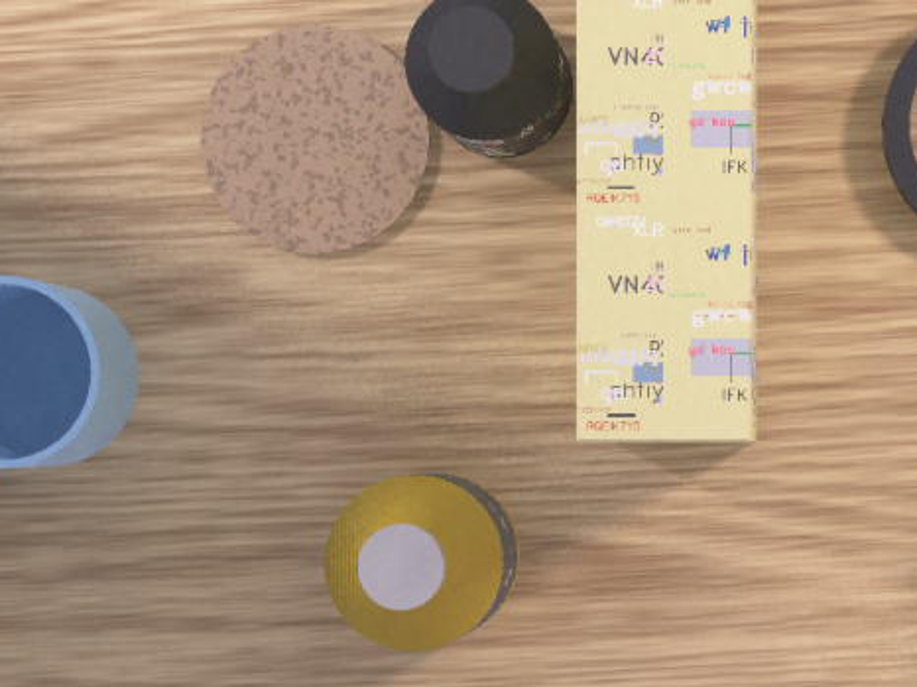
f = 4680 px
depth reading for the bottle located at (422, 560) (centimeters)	164
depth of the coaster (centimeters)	180
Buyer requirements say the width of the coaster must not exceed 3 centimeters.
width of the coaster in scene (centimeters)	9
